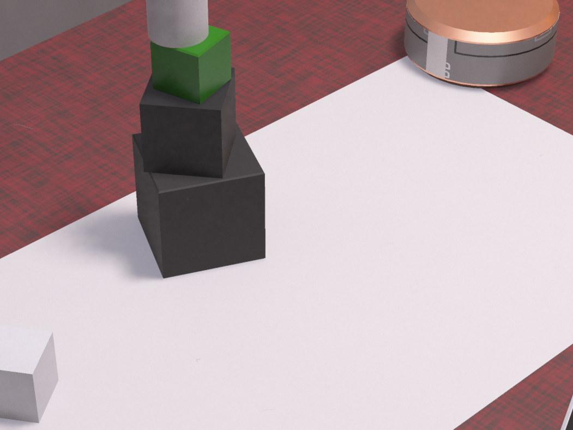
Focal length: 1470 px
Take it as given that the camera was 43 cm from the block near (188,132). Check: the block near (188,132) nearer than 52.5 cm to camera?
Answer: yes
